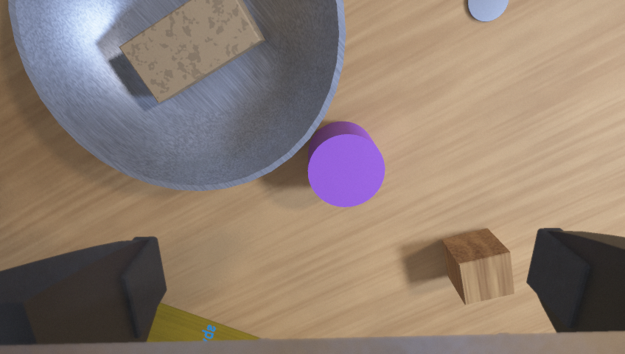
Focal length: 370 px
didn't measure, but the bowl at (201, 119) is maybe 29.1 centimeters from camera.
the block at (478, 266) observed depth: 21.8 centimeters
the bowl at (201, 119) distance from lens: 21 centimeters
